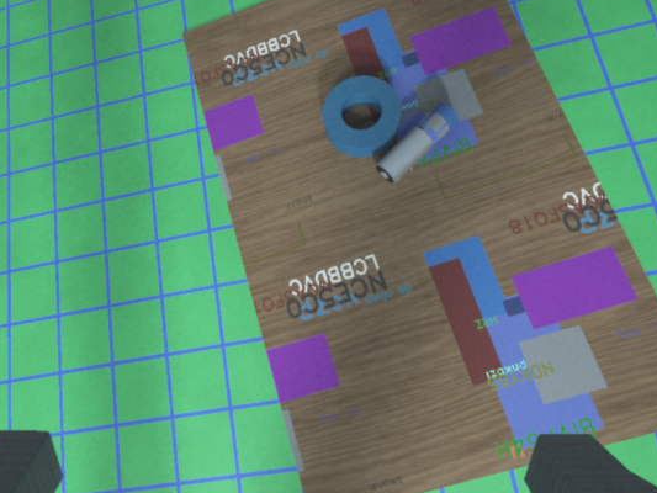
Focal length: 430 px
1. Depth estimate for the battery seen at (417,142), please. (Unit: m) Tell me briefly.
Close to 0.329 m.
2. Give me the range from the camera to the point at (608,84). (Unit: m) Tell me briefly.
Around 0.348 m.
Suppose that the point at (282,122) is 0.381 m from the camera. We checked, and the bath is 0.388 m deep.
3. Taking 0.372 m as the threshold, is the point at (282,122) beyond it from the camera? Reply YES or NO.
YES
